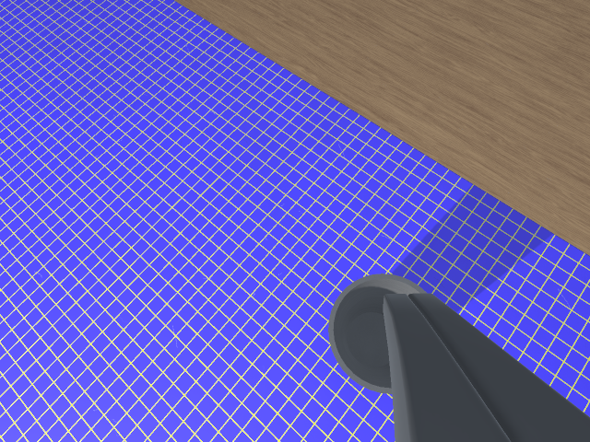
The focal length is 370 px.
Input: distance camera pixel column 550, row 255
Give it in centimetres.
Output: 29.2 cm
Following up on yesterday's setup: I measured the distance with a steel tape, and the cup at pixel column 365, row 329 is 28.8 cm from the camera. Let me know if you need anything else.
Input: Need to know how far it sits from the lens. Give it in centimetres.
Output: 28.8 cm
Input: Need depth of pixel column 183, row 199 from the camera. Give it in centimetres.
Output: 35.2 cm
